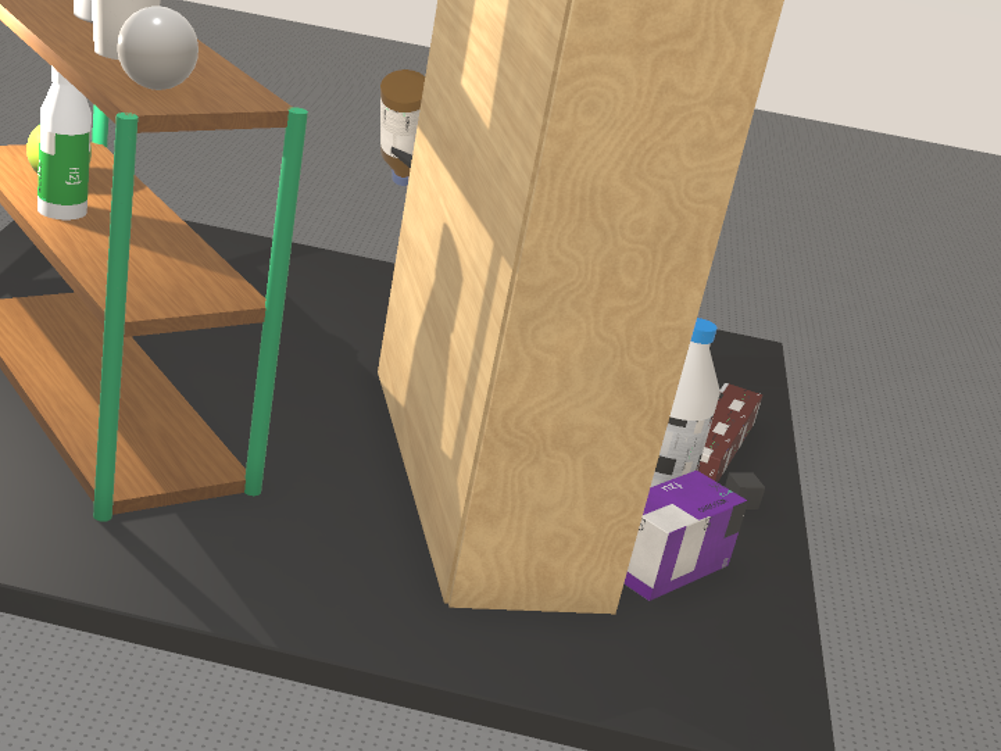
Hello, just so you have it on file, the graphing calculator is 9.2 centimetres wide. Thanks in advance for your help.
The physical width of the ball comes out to 6 centimetres.
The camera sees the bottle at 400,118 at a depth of 182 centimetres.
